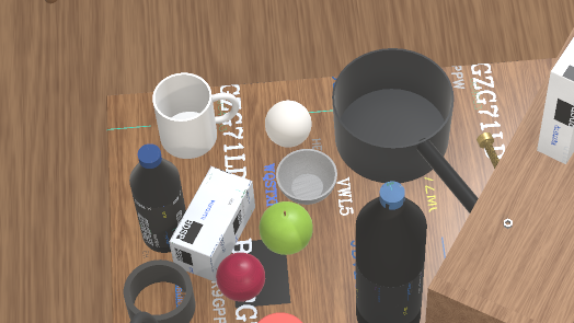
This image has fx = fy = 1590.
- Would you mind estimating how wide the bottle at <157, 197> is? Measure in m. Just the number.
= 0.06
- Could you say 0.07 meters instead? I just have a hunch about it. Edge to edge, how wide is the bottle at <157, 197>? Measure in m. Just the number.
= 0.06
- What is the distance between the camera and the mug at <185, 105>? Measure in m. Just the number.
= 2.31
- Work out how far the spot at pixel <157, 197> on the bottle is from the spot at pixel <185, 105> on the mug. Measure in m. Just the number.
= 0.26
